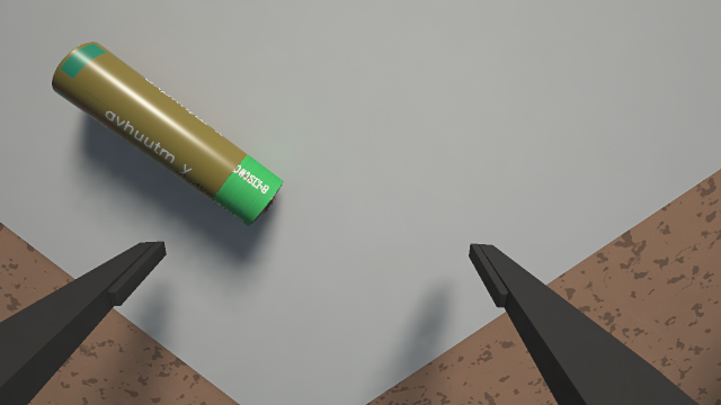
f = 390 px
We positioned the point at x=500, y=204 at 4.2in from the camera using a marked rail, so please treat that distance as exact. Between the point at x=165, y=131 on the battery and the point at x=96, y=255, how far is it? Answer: 2in.
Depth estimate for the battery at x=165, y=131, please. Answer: 3.3in.
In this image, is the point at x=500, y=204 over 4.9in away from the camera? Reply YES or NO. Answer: NO.
